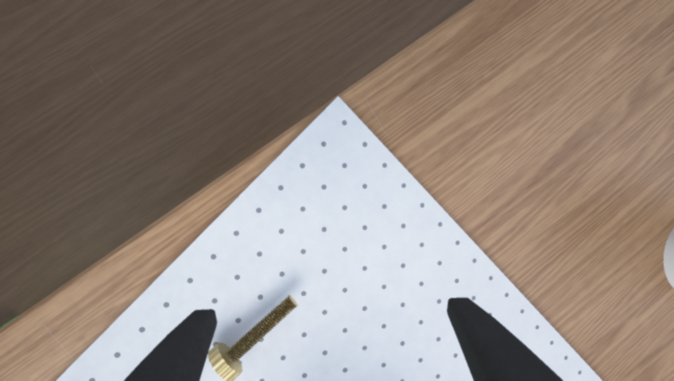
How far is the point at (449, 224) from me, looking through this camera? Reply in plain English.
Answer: About 231 millimetres from the camera.
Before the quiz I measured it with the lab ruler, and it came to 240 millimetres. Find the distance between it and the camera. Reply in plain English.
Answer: 240 millimetres, as you mentioned.
